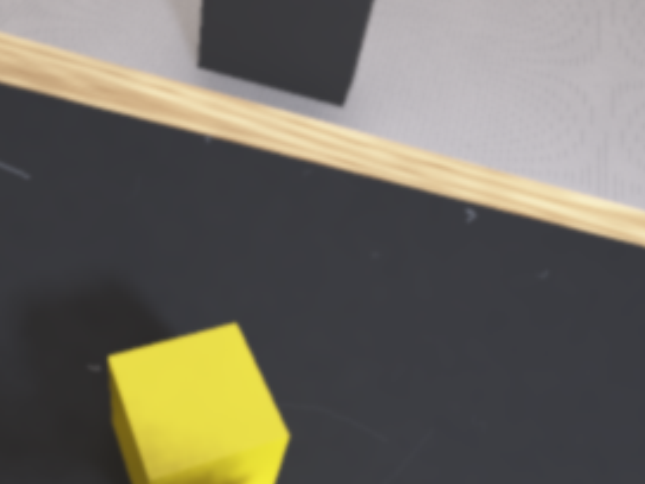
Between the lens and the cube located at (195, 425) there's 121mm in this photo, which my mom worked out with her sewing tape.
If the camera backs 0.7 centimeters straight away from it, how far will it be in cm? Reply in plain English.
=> Going by the figure you gave, it's 12.8 centimeters.
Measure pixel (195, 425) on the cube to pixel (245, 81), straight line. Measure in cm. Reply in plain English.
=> I get 136.5 centimeters.
